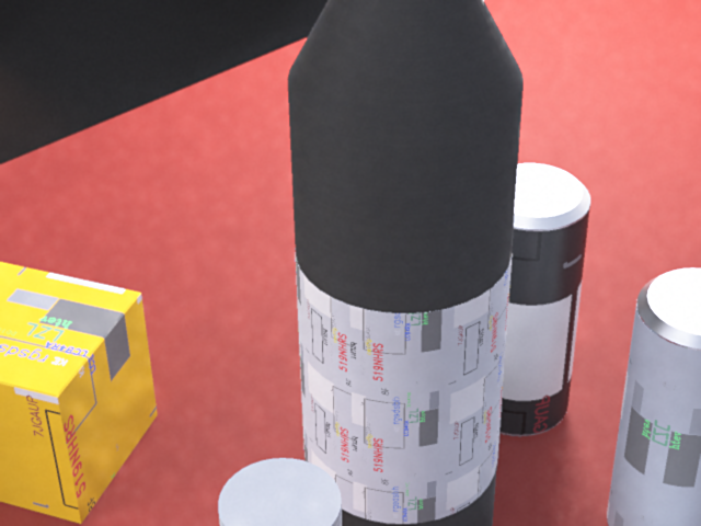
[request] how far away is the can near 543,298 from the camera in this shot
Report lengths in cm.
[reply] 61.9 cm
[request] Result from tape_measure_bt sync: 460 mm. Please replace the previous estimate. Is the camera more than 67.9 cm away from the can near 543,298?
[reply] No
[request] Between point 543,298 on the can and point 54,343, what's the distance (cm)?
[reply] 16.9 cm
